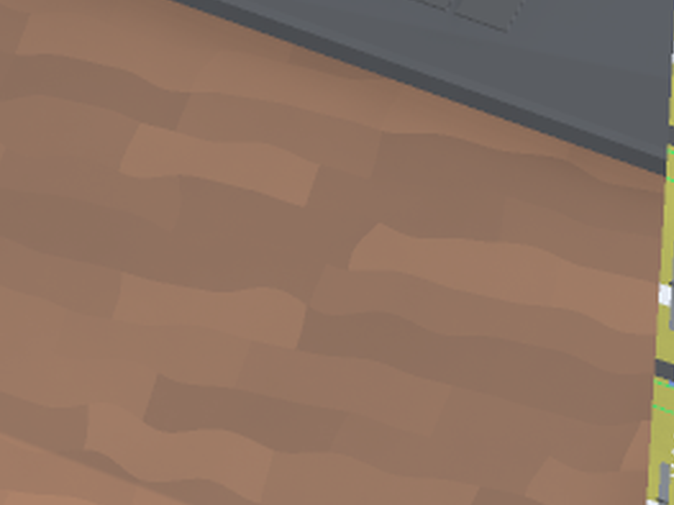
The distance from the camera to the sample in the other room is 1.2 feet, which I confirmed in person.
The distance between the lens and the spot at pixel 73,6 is 5 feet.
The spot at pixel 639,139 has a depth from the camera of 4.8 feet.
